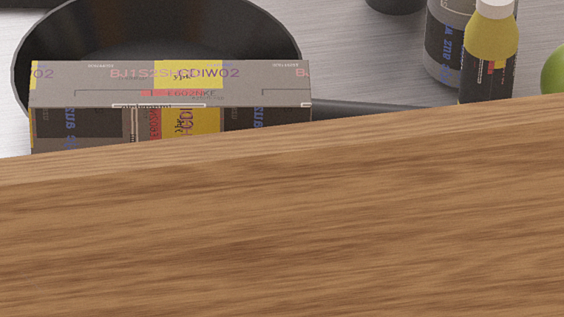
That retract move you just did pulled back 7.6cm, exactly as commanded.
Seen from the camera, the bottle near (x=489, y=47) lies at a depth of 170.3cm.
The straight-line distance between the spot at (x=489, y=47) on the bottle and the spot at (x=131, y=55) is 31.4cm.
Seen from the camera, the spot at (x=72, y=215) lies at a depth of 101cm.
